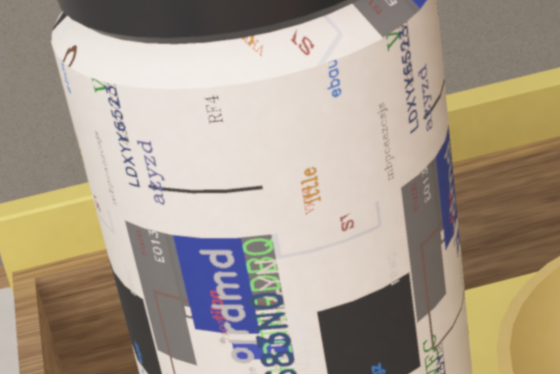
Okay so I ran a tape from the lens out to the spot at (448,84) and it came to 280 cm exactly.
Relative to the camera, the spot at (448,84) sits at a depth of 280 cm.
